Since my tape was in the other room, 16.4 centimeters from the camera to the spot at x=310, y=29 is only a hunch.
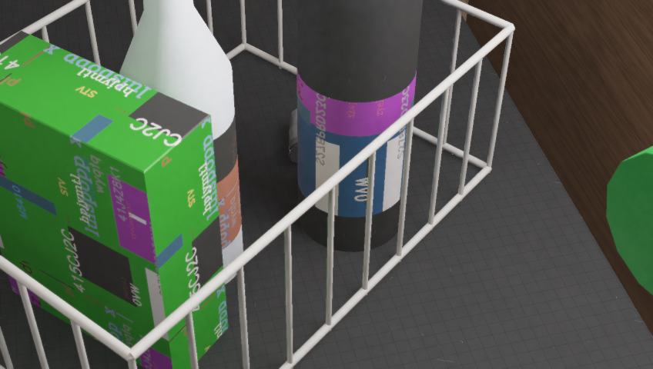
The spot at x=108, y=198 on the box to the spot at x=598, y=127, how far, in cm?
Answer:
73.8
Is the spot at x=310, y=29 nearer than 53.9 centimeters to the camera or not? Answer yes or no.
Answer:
no
